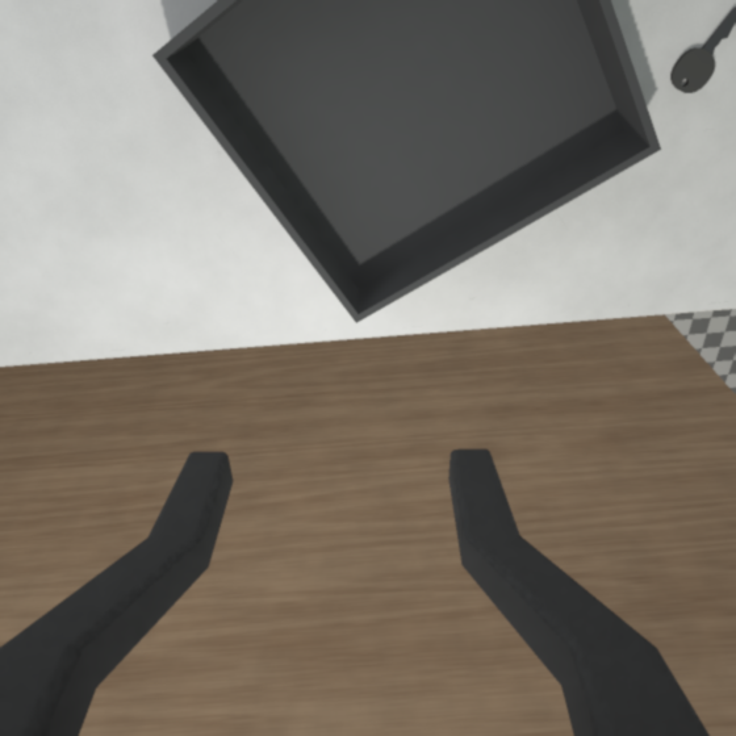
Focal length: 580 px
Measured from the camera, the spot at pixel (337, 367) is 1.013 metres away.
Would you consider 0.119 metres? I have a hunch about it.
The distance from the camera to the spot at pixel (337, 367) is 1.013 metres.
